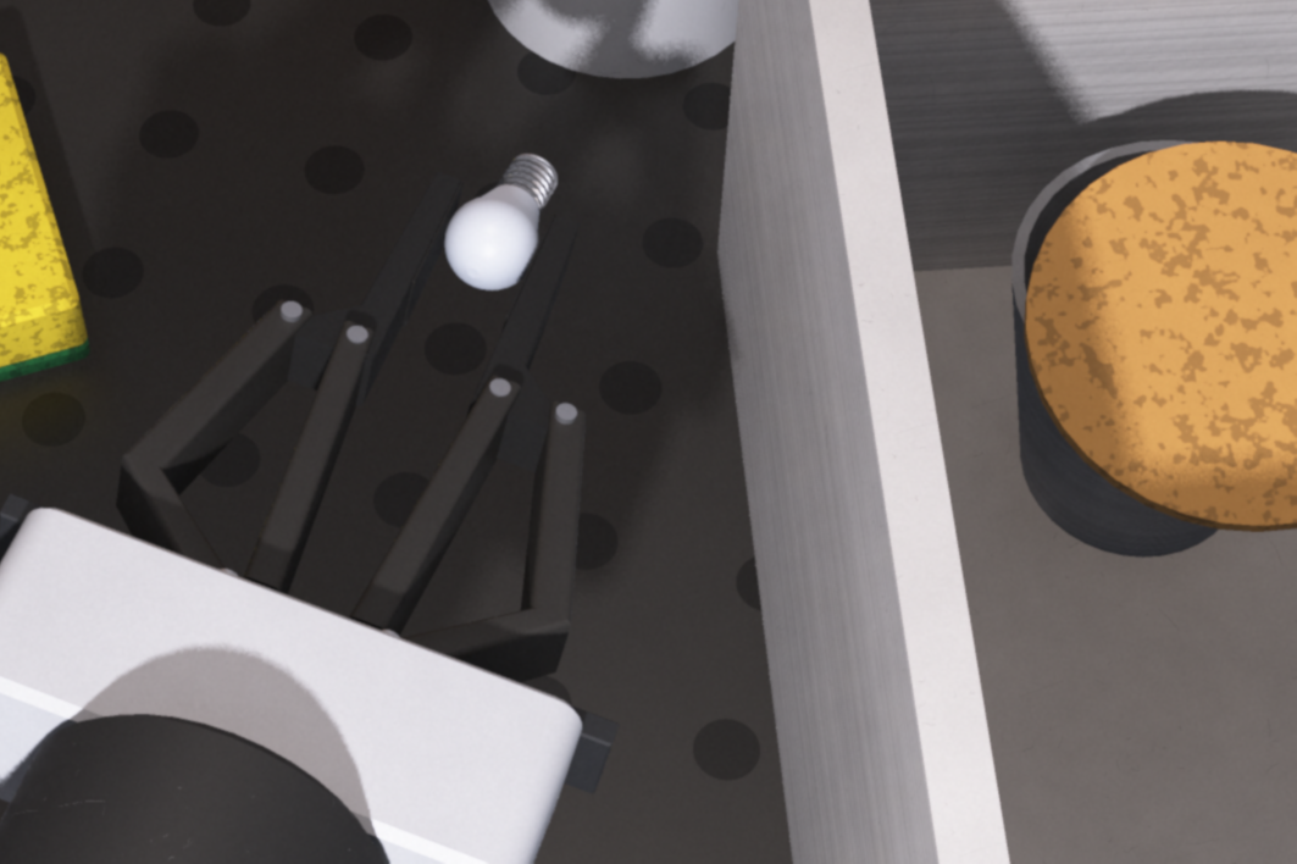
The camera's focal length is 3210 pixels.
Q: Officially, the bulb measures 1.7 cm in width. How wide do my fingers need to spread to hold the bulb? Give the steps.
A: Real size ≈ 1.7 cm, as given
So the width is 1.7 cm.
